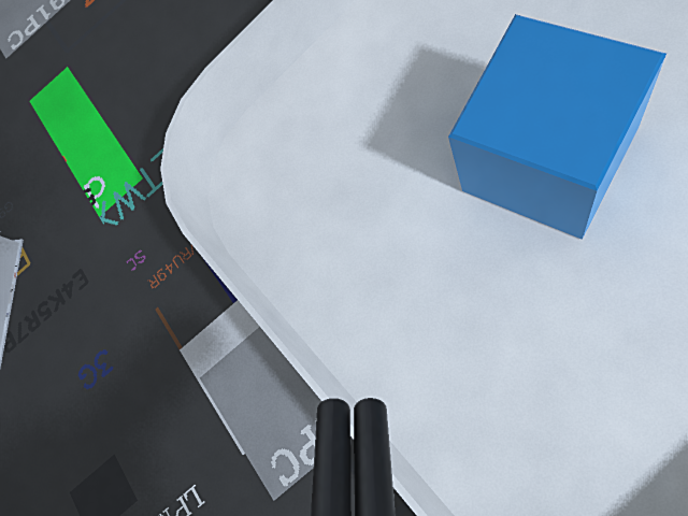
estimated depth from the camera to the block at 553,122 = 18cm.
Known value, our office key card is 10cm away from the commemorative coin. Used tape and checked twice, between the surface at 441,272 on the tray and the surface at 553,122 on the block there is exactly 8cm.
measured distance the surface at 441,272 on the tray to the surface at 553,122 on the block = 8cm.
